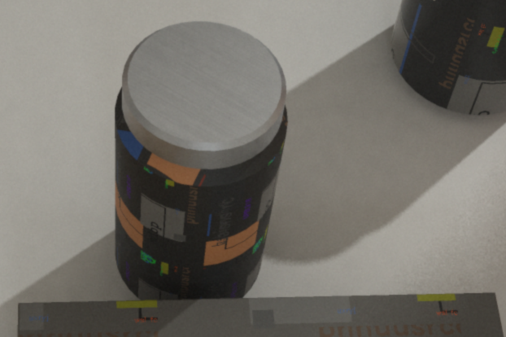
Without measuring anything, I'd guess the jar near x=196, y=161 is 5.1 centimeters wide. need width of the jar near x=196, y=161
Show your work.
Depth ≈ 46.4 cm
Opposite edges: (115, 160), (281, 160)
Apparent size = 281 − 115 = 166 px
Focal length ≈ 1250 px
Real size = depth × apparent size ÷ focal length = 46.4 × 166 ÷ 1250 = 6.2 cm
